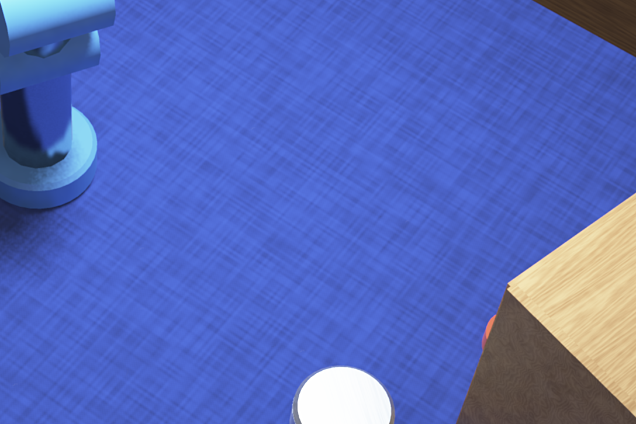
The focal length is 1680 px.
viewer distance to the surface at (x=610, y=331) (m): 1.21
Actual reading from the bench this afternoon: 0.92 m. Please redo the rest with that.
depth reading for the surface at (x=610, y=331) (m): 0.92
